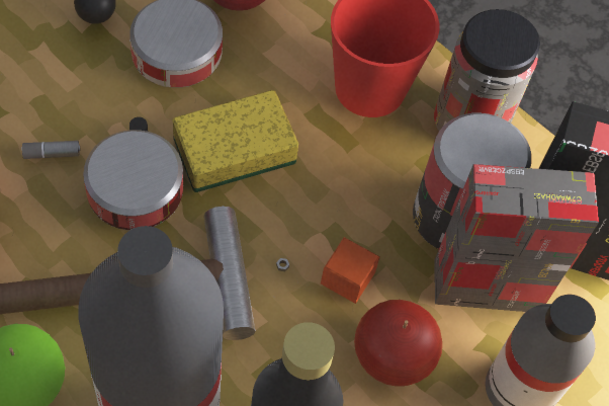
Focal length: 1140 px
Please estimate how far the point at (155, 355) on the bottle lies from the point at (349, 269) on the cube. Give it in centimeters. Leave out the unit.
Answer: 30.3
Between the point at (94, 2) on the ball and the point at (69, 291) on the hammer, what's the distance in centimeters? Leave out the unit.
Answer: 28.9
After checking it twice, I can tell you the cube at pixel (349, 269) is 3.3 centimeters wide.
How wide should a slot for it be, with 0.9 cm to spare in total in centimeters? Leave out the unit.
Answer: 4.2
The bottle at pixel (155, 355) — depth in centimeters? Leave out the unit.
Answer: 60.2
